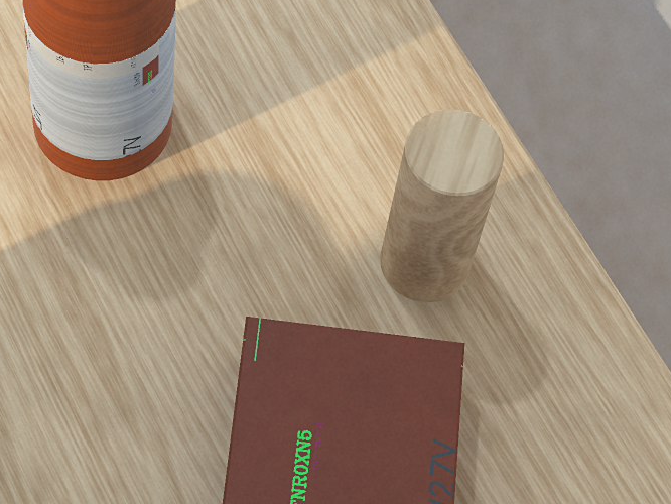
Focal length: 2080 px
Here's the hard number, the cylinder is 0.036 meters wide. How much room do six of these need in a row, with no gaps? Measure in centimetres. 21.6 cm
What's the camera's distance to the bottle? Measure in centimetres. 77.1 cm
